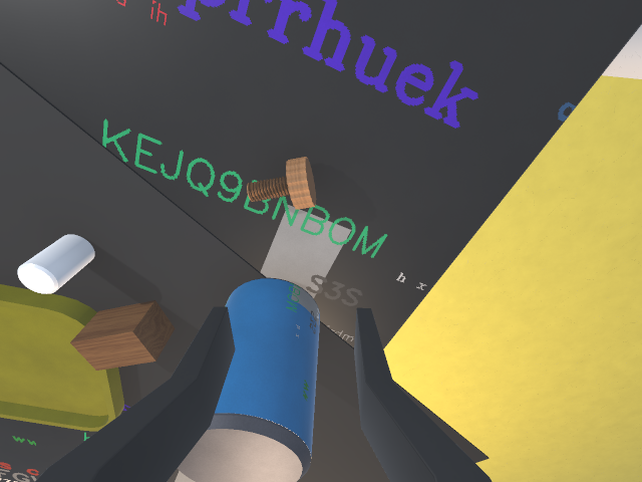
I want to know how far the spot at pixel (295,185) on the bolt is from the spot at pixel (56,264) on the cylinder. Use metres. 0.162 m
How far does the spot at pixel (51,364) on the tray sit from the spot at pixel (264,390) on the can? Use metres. 0.266 m
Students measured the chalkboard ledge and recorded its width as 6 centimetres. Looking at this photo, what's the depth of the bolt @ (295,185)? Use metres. 0.172 m
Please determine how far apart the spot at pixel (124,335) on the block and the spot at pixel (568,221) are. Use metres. 1.161 m
